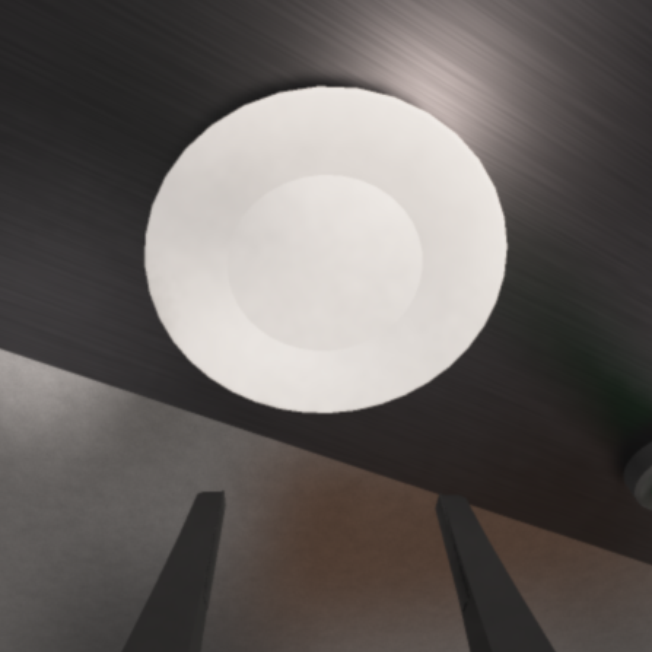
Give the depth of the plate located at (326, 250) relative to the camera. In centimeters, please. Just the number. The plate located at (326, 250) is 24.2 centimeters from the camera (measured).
24.2
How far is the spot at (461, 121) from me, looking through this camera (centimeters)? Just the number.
21.3
